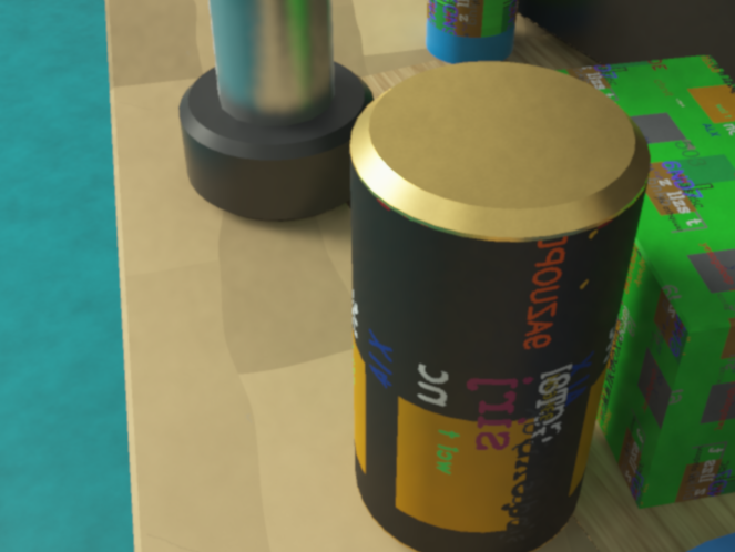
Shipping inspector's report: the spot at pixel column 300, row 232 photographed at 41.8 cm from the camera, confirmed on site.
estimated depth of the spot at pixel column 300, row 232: 41.8 cm
